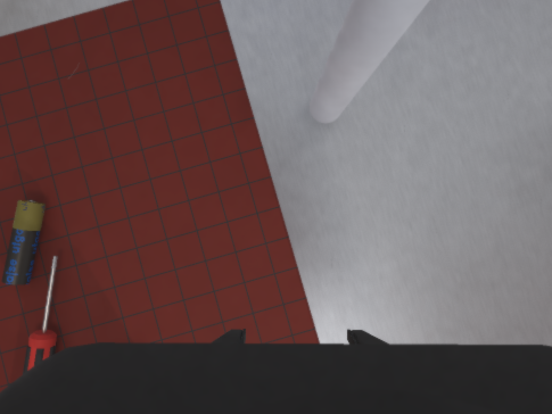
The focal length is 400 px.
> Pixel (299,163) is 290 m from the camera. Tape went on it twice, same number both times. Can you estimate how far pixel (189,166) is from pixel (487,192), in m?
Around 1.006 m
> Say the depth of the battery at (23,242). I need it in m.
Around 0.327 m
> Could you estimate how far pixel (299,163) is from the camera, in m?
290 m can't be right. It looks like about 1.098 m.
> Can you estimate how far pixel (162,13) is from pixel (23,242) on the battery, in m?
Around 0.235 m
